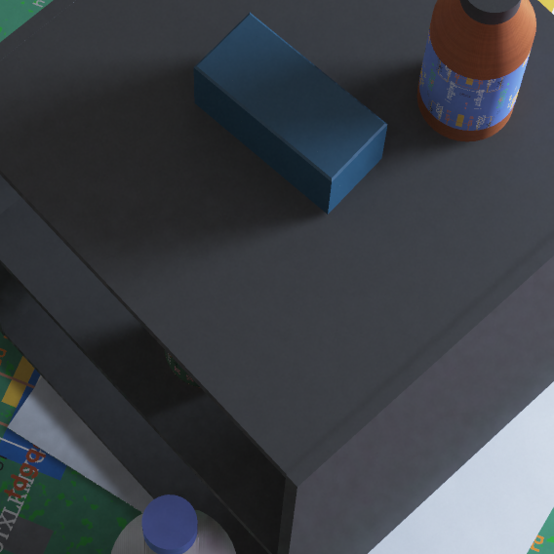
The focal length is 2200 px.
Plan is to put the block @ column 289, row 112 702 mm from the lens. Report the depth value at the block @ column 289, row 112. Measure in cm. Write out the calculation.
Physical span ~ 10.4 cm
Endpoints: (213, 48), (364, 175)
Apparent span = sqrt((364 - 213)**2 + (175 - 48)**2) = 197 px
Depth = focal length * physical span / apparent span = 2200 * 10.4 / 197 = 116.1 cm
